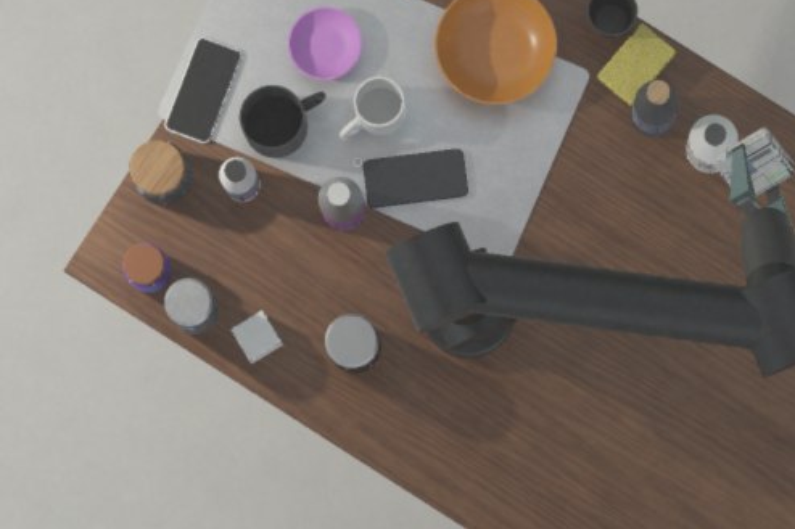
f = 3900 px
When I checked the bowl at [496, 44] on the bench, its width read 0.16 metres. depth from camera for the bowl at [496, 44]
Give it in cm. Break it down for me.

Actual size ≈ 16.0 cm, as given
Edges: (453, 86), (537, 2)
Apparent size = √((537 − 453)² + (86 − 2)²) = 119 px
Distance = focal length × actual size ÷ apparent size = 3900 × 16.0 ÷ 119 = 524.4 cm
